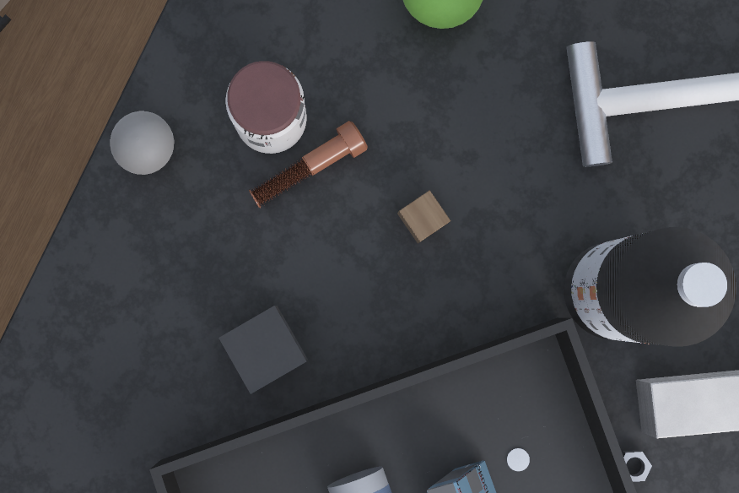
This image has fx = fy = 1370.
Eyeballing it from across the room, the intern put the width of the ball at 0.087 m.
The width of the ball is 0.055 m.
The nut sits 1.215 m from the camera.
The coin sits 1.222 m from the camera.
